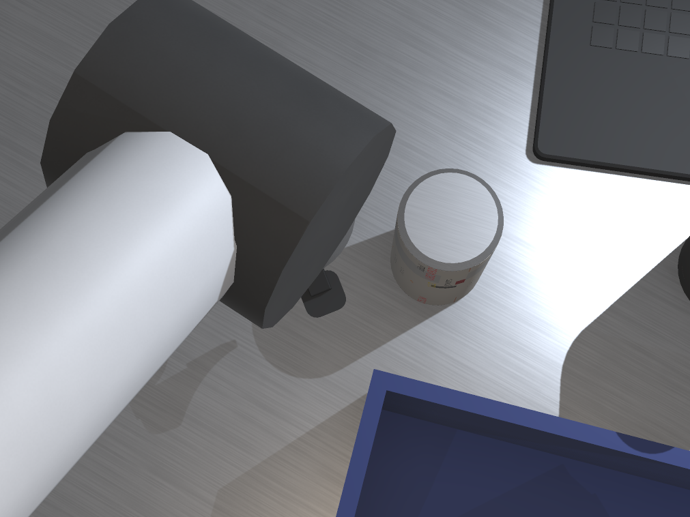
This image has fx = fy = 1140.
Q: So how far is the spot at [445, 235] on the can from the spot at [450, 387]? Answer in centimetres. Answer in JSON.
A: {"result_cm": 14.6}
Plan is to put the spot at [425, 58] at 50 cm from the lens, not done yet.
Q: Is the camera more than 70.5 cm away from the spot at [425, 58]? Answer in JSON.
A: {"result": true}
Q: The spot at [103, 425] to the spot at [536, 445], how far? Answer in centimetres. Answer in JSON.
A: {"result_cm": 42.4}
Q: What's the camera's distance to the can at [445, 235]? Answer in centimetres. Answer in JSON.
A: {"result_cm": 70.2}
